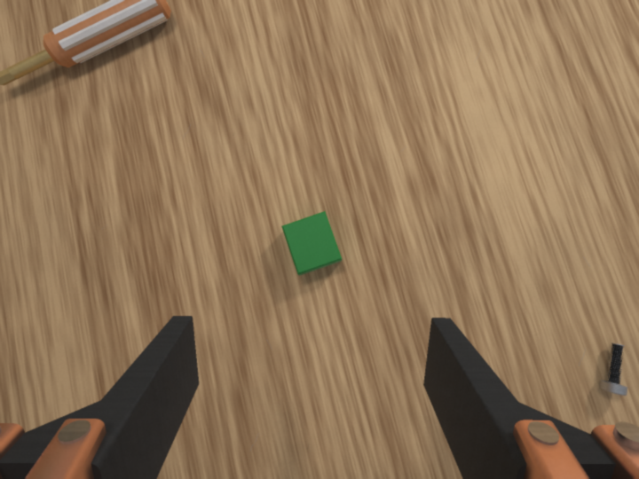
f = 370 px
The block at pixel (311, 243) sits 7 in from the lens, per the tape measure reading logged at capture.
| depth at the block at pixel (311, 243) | 7 in |
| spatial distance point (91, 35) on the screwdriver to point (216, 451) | 8.8 in |
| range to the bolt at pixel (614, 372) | 6.7 in |
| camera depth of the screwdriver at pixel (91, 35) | 7.6 in |
